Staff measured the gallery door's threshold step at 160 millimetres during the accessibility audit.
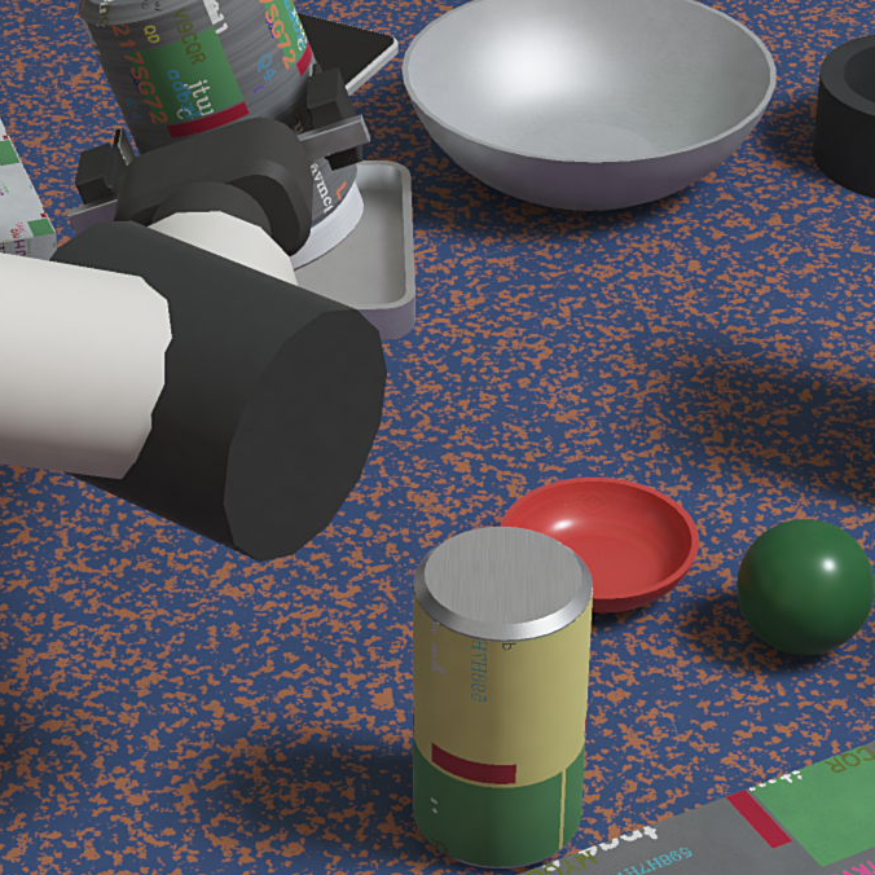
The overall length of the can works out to 133 millimetres.
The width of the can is 65 millimetres.
